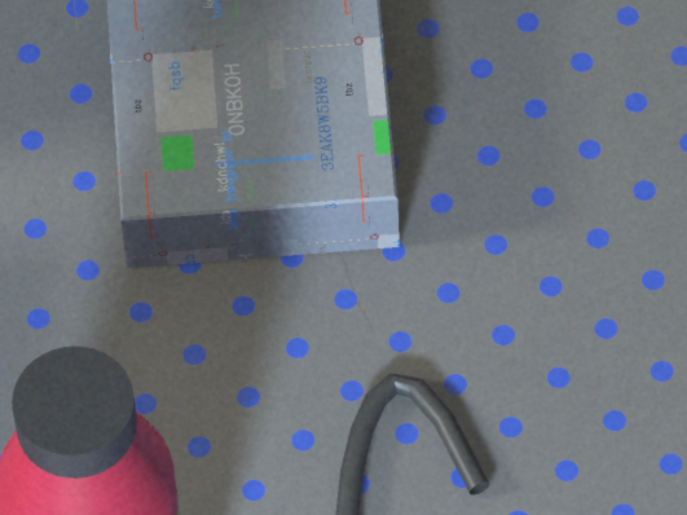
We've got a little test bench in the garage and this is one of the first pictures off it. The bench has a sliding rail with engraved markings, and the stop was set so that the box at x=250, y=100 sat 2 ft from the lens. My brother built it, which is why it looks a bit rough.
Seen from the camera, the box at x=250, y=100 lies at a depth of 2 ft.
